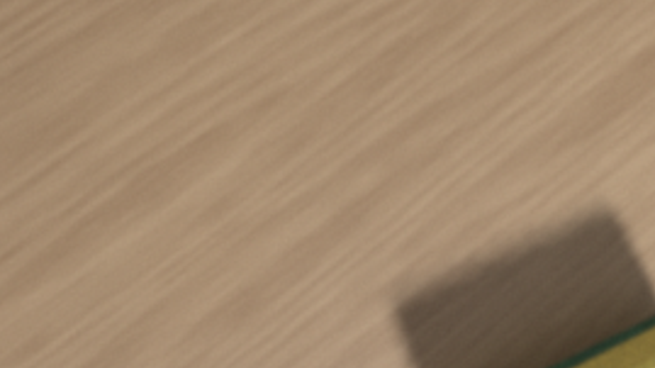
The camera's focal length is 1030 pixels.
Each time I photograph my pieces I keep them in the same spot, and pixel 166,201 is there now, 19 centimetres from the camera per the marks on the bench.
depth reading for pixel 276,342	20 centimetres
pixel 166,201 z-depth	19 centimetres
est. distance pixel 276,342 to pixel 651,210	8 centimetres
